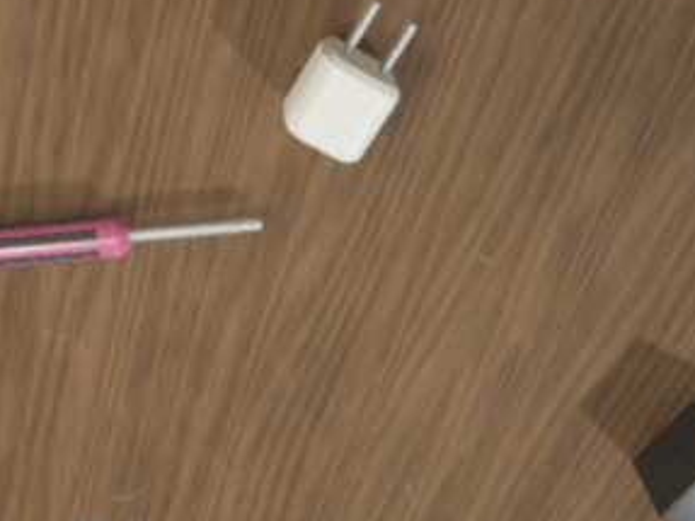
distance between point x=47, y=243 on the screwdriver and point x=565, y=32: 0.18 m
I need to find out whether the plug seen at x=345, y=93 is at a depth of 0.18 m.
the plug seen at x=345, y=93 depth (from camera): 0.258 m
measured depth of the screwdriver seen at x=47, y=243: 0.29 m
